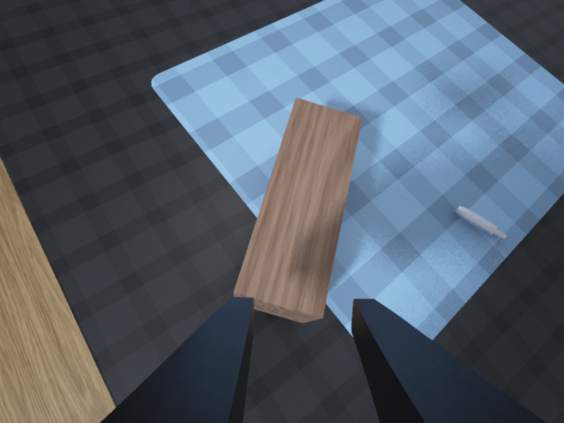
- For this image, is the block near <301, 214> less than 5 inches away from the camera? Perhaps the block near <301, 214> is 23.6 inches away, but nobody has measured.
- nope
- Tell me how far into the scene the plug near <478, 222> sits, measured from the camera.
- 9.9 inches or so.
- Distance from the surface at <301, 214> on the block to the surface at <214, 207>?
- It's about 3.2 inches.
